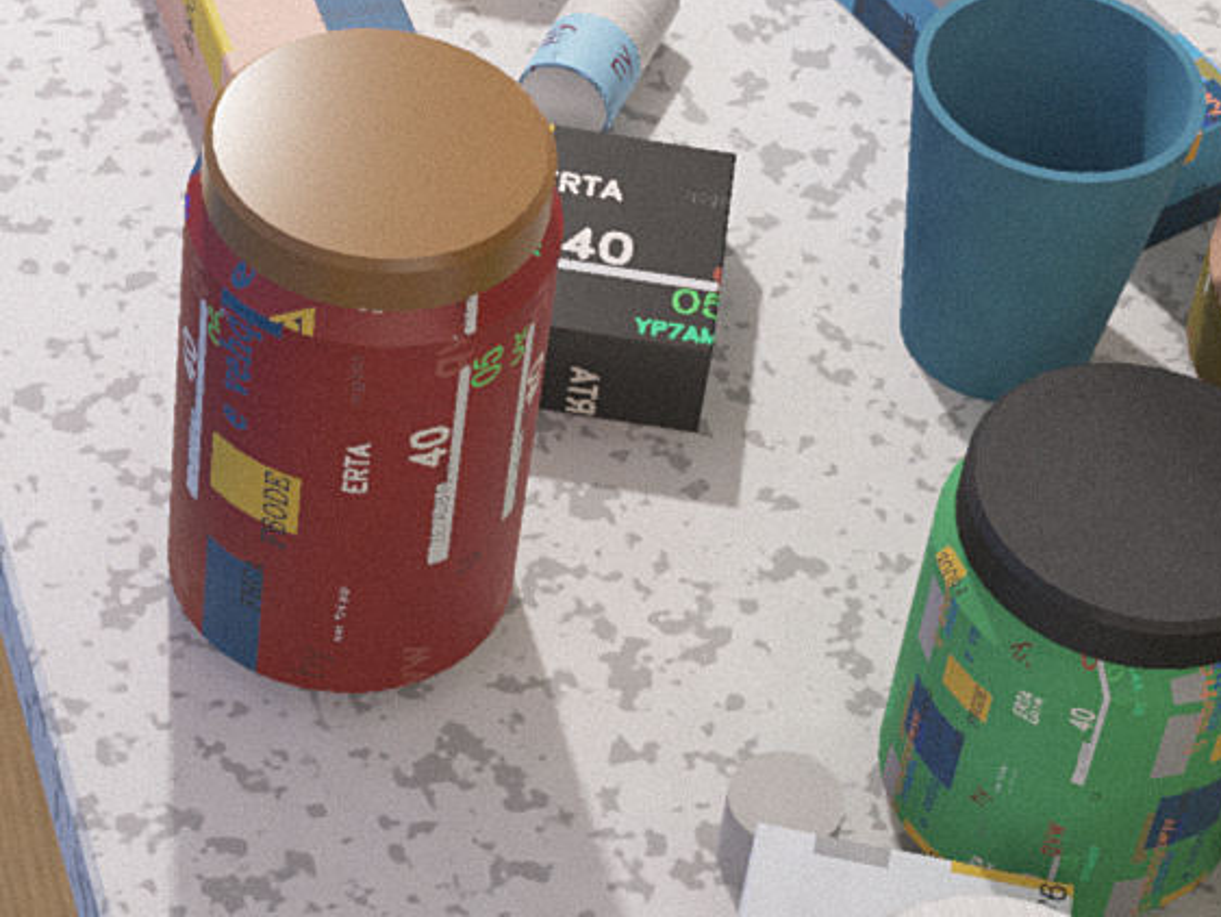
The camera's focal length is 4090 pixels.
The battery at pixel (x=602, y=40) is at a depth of 104 cm.
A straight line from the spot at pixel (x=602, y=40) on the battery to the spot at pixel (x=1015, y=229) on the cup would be 14 cm long.
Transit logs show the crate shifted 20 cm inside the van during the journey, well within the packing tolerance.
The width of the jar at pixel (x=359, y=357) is 8 cm.
